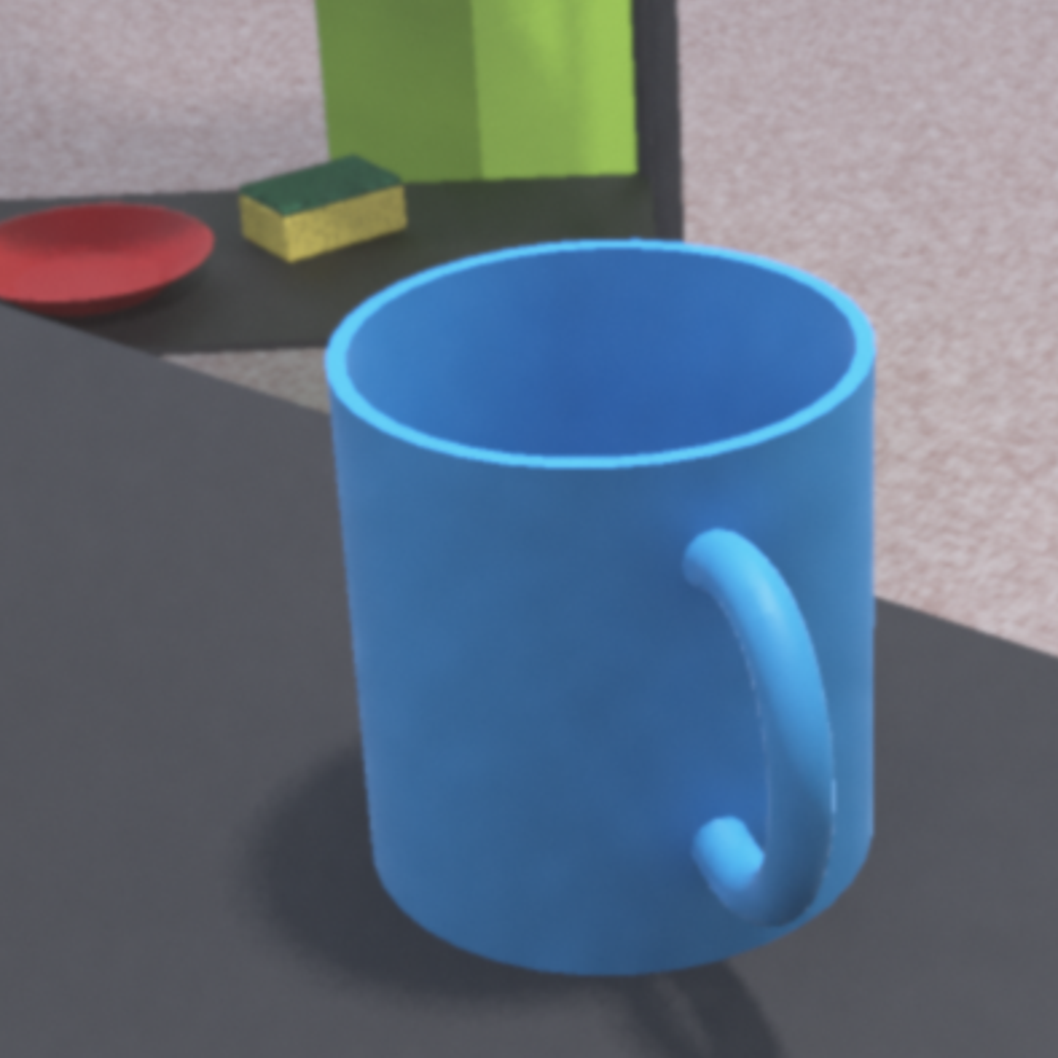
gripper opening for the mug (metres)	0.085
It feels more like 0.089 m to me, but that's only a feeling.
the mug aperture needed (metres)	0.085
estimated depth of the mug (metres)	0.431
